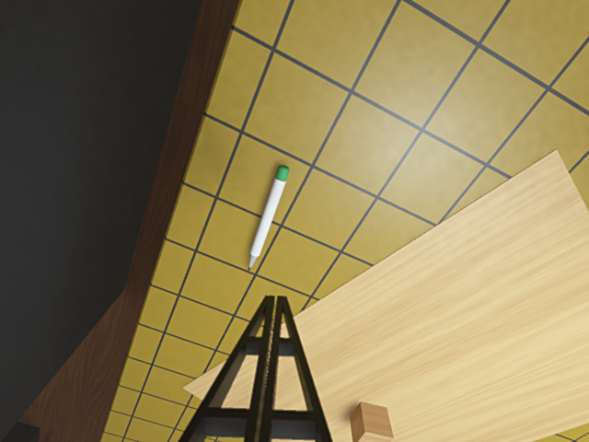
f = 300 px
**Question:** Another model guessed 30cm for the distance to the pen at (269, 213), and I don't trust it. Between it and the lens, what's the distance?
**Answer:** 21.8cm.

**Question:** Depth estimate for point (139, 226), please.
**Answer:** 101.7cm.

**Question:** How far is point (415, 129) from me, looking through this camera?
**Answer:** 19.5cm.

